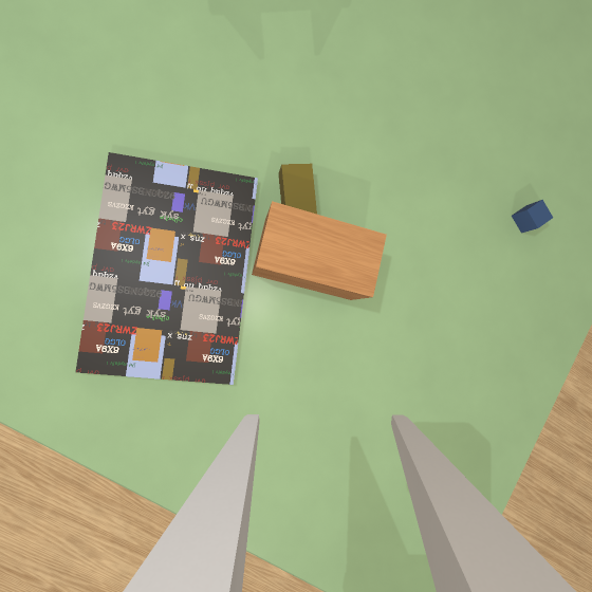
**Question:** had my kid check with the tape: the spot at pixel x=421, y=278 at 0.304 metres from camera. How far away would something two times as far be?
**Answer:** 0.608 metres.

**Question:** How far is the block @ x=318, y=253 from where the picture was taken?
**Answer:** Roughly 0.242 metres.

